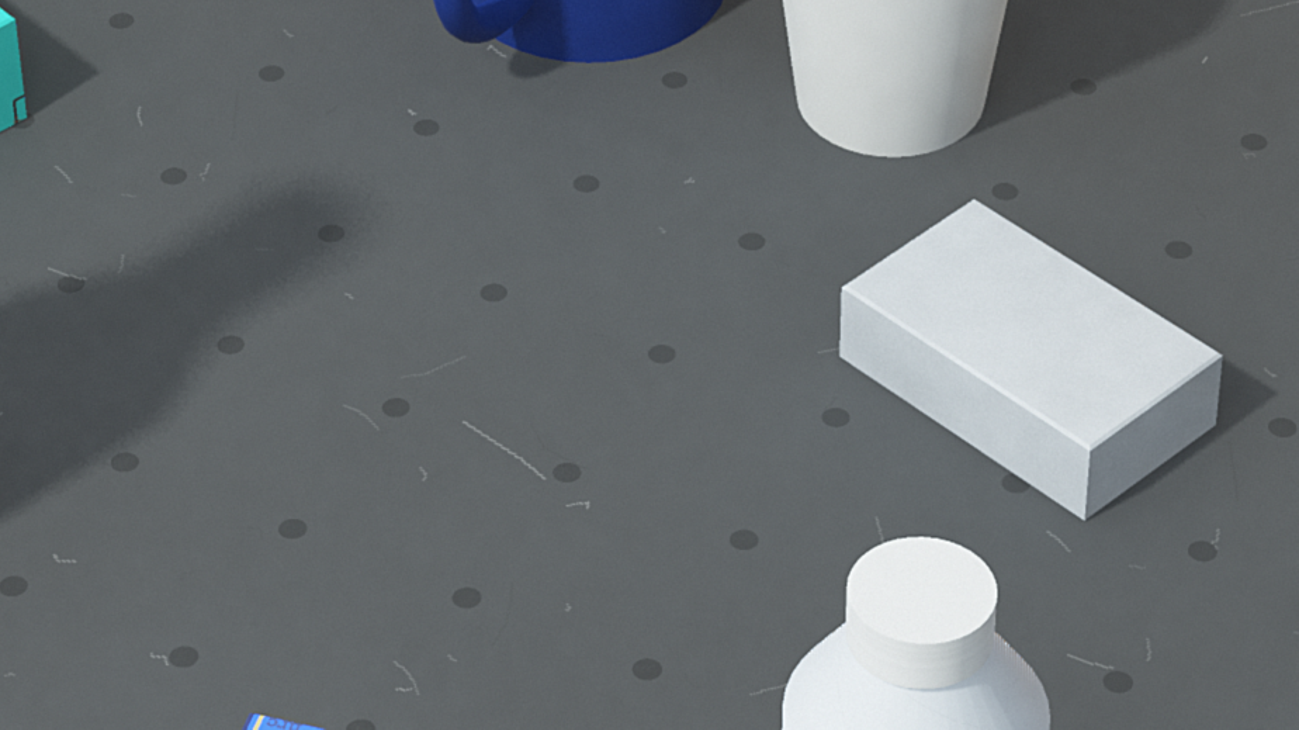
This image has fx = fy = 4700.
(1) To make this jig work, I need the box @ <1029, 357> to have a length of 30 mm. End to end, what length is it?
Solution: 86 mm.
